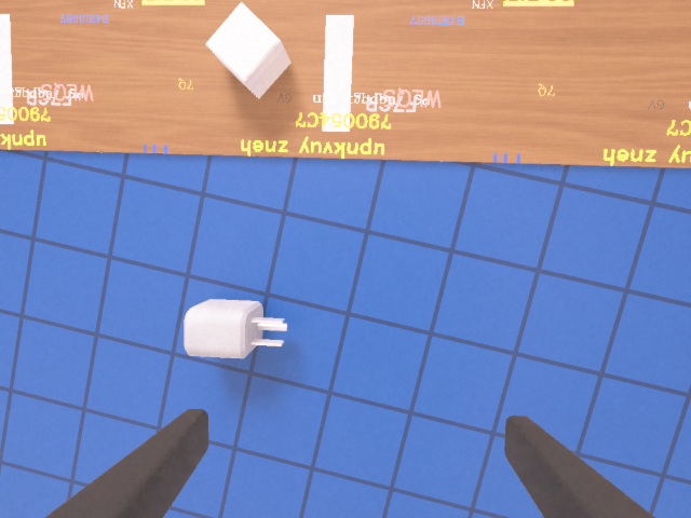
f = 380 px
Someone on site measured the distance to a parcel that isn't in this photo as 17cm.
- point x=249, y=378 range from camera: 24cm.
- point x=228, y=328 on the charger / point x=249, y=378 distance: 6cm.
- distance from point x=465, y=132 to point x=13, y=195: 29cm.
